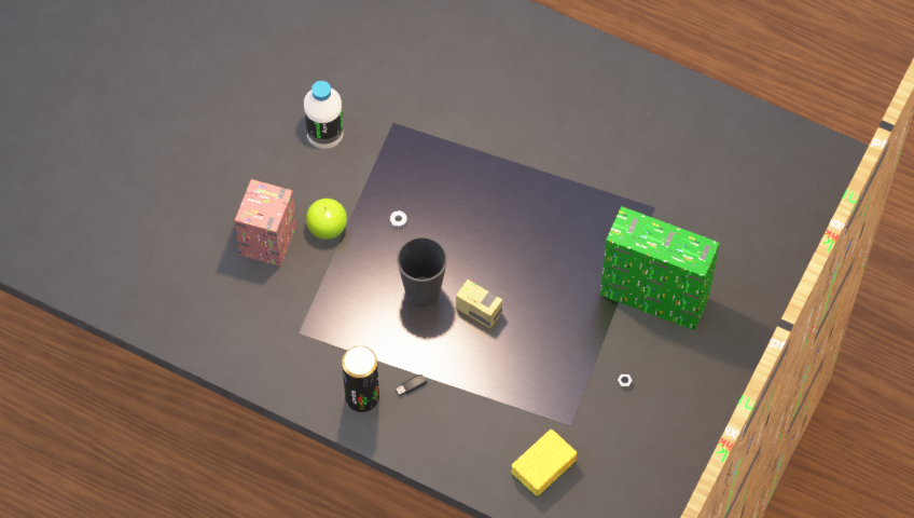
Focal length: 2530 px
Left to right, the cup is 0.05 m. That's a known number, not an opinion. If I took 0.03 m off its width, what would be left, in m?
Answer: 0.02 m
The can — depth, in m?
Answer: 2.73 m
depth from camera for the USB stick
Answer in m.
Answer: 2.82 m
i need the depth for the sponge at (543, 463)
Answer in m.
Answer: 2.76 m
